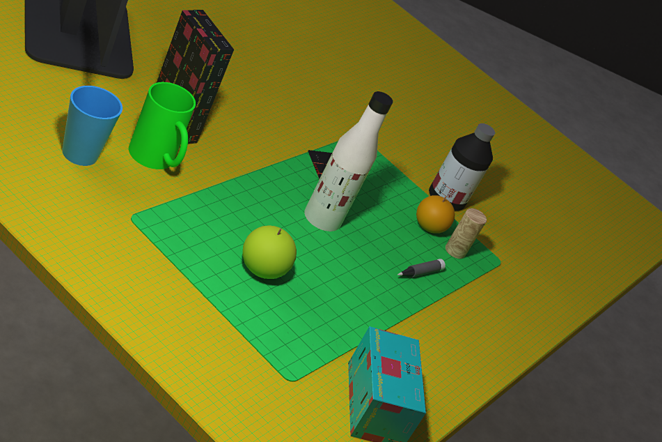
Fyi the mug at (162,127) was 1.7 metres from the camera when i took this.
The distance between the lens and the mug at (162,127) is 1.7 metres.
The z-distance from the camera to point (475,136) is 1.9 metres.
